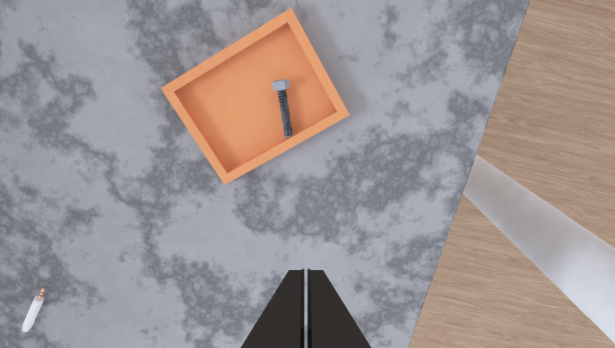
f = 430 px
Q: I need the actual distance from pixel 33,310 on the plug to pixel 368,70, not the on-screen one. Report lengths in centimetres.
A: Roughly 39.4 centimeters
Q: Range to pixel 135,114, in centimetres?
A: Roughly 37.2 centimeters
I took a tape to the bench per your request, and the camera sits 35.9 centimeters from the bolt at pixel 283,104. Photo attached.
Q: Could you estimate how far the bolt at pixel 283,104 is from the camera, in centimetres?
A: 35.9 centimeters
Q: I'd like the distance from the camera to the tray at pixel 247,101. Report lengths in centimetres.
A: Roughly 36.7 centimeters
